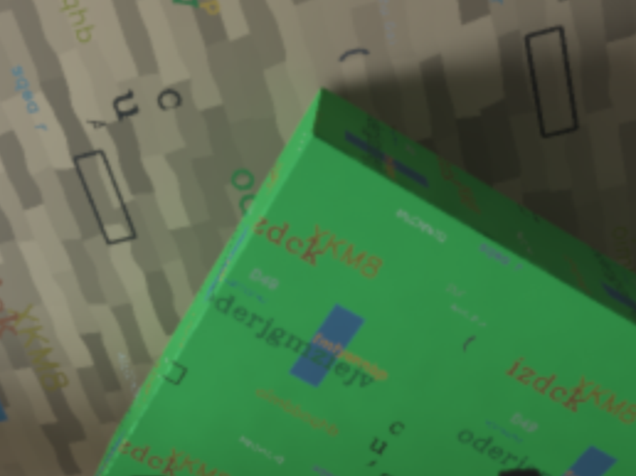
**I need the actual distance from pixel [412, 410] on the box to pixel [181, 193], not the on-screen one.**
4.5 inches

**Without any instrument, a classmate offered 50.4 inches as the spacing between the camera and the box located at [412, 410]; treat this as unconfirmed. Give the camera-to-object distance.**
9.8 inches

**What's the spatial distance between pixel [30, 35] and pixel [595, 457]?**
9.1 inches

